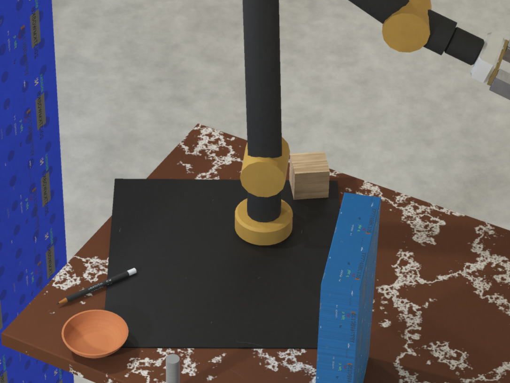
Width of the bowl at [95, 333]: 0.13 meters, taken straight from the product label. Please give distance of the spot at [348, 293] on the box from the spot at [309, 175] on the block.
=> Straight line: 0.81 meters.
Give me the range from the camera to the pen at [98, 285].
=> 3.89 meters.
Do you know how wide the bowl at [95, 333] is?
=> 0.13 meters
